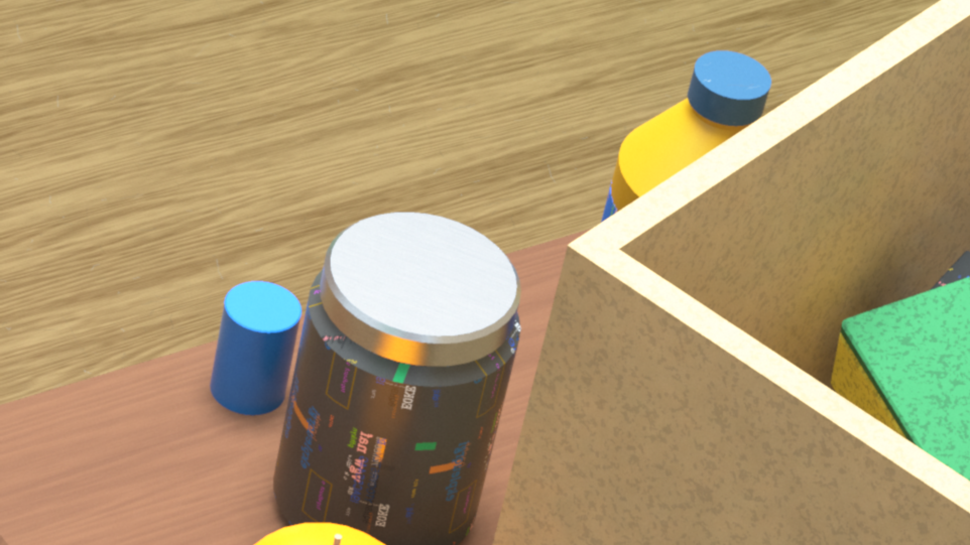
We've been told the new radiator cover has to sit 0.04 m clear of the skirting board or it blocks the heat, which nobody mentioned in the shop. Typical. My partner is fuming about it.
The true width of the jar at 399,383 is 0.08 m.
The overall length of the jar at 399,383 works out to 0.12 m.
